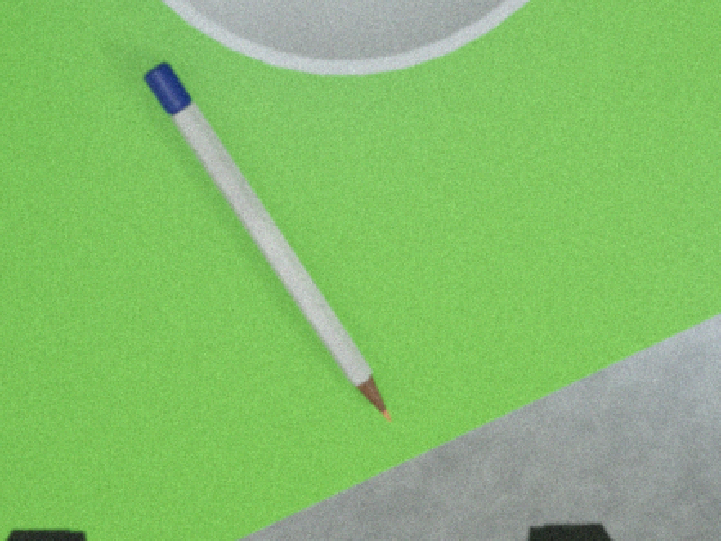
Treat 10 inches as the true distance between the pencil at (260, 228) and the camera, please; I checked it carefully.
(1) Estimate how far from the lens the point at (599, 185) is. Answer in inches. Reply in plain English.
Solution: 10.5 inches.
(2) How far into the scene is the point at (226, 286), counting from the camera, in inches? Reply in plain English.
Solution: 10.7 inches from the camera.
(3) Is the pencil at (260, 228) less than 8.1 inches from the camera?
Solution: No
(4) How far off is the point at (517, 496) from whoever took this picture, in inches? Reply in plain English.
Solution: It's 70.5 inches away.
